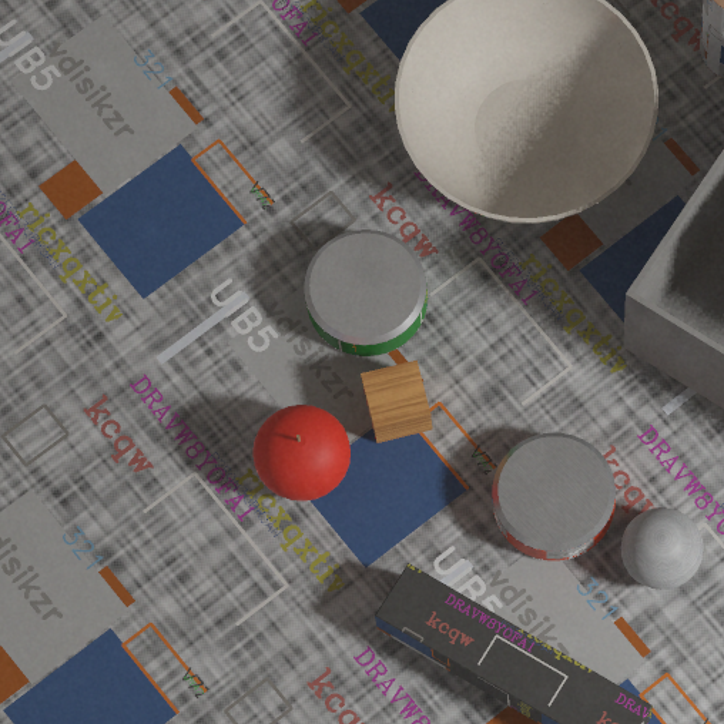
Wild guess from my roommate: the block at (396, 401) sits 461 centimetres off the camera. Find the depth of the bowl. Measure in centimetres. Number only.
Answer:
283
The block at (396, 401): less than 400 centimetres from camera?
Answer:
Yes.
